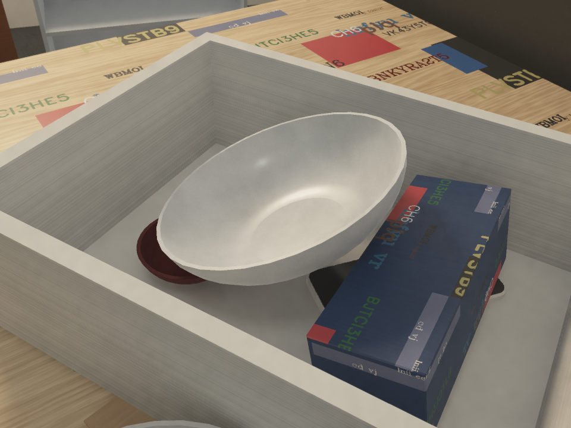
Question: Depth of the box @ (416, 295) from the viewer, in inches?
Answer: 14.6 inches

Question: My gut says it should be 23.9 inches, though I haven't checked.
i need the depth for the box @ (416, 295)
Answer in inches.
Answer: 14.6 inches

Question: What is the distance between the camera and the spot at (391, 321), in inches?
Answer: 14 inches

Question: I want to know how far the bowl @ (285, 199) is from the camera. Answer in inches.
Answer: 19.5 inches

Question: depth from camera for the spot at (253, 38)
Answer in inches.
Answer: 33.4 inches

